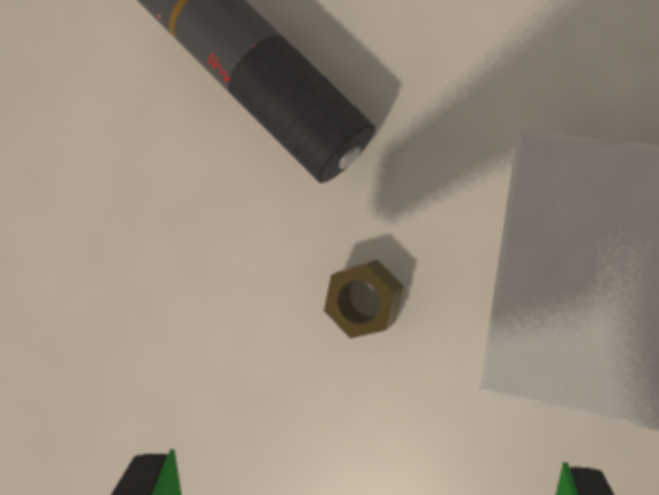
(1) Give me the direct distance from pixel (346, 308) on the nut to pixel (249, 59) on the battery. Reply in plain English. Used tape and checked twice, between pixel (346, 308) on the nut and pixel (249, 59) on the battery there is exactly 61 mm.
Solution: Going straight from pixel (346, 308) on the nut to pixel (249, 59) on the battery covers 61 mm.
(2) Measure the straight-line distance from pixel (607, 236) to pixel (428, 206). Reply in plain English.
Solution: In the real scene, pixel (607, 236) and pixel (428, 206) are separated by 59 mm, point to point.
